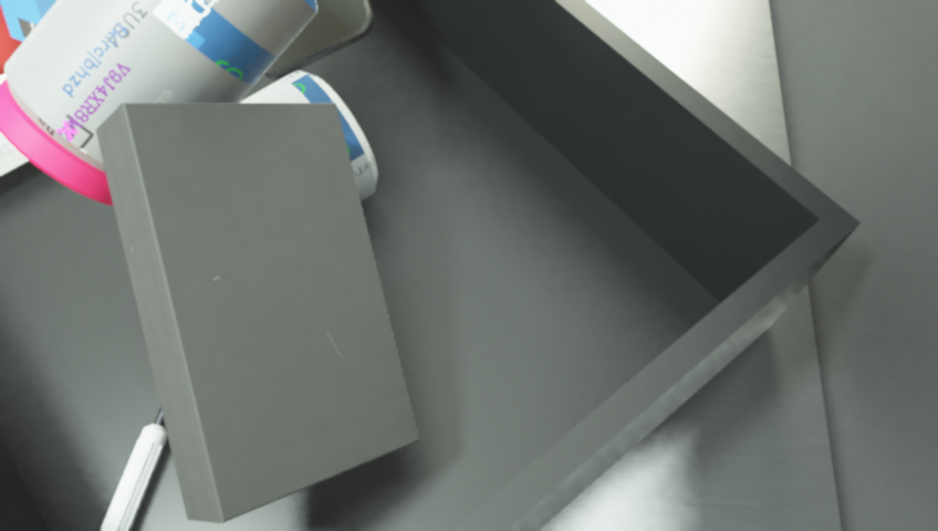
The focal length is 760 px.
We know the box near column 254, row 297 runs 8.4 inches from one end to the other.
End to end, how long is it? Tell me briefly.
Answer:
8.4 inches, going by the figure you gave.
